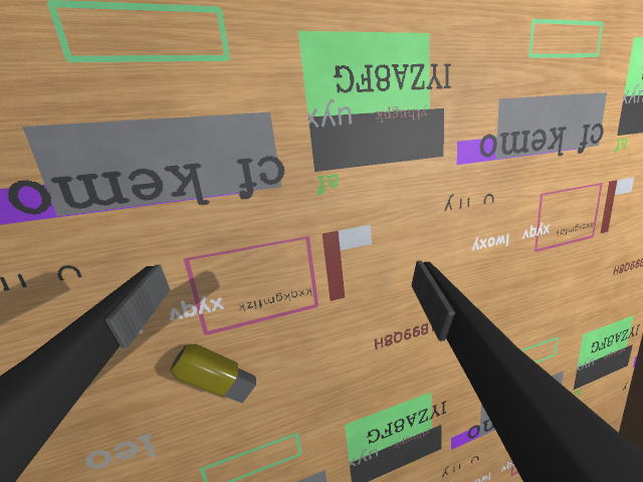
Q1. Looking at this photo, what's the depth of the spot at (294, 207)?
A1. The spot at (294, 207) is at a depth of 17.8 centimetres.

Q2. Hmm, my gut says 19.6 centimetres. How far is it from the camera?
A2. The spot at (294, 207) is at a depth of 17.8 centimetres.

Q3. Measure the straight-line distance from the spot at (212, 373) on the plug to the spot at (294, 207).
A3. The straight-line distance between the spot at (212, 373) on the plug and the spot at (294, 207) is 12.3 centimetres.

